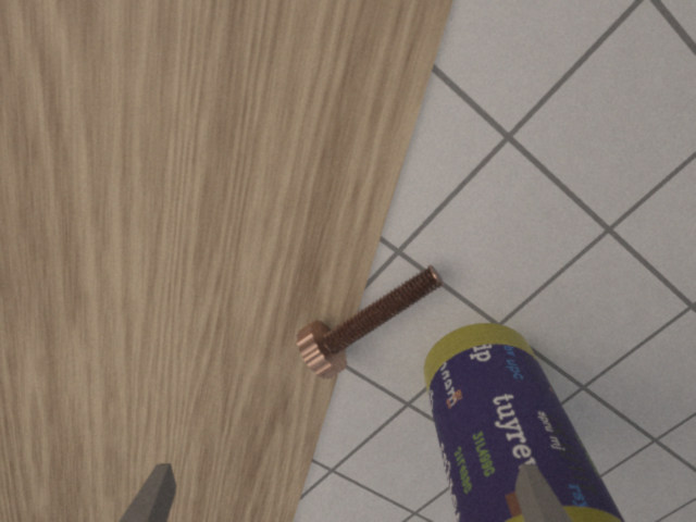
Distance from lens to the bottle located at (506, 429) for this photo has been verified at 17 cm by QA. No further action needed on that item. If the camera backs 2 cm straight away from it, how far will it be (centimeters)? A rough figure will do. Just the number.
19
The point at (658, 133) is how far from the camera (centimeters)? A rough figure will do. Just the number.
18
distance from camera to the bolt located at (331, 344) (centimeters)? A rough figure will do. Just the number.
20
